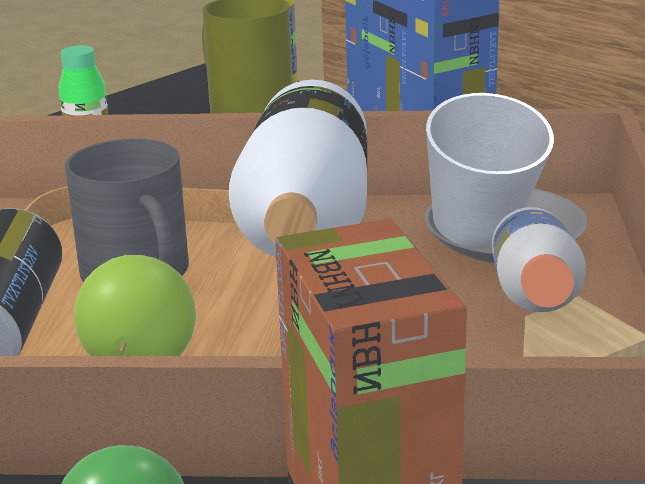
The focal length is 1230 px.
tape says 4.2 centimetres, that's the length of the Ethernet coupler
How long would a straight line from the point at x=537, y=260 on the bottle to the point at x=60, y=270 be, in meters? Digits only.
0.394
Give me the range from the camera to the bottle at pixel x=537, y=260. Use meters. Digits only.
0.73
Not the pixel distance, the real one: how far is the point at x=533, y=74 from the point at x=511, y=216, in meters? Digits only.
0.517
